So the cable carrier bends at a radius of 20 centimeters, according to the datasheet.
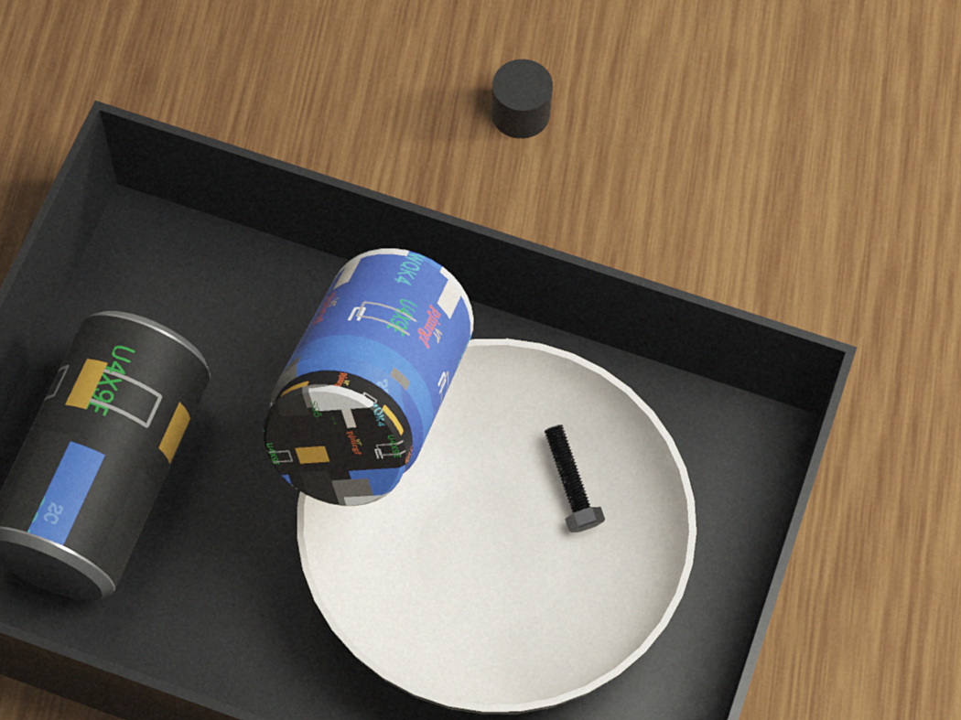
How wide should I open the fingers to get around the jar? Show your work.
Depth ~ 97.4 cm
Endpoints: (299, 343), (438, 412)
Apparent size = sqrt((438 - 299)**2 + (412 - 343)**2) = 155 px
Focal length ~ 2290 px
True size = depth * apparent size / focal length = 97.4 * 155 / 2290 = 6.6 cm
